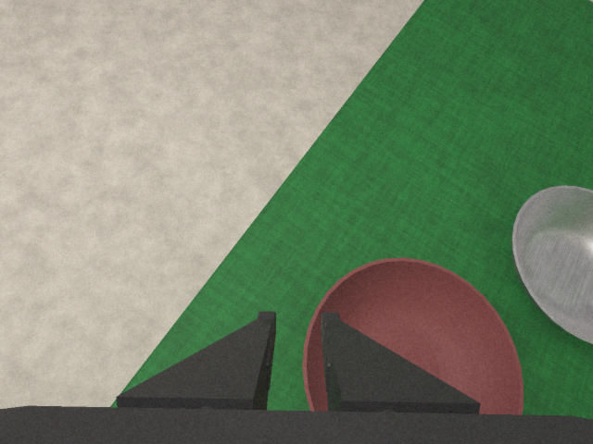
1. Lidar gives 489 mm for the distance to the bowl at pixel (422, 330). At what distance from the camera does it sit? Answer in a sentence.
That's 489 mm.
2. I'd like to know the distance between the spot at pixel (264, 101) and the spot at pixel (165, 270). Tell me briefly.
Straight line: 837 mm.
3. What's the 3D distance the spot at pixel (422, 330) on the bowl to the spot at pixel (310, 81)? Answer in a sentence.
I get 1576 mm.
